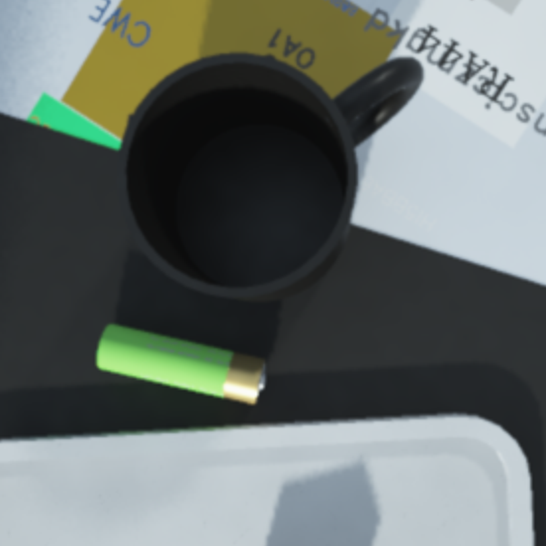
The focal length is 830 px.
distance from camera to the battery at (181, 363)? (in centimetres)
around 32.5 cm
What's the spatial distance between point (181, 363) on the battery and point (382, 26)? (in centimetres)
around 15.8 cm
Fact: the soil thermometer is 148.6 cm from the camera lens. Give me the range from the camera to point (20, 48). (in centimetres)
around 35.4 cm
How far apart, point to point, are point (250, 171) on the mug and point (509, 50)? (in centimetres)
around 11.5 cm
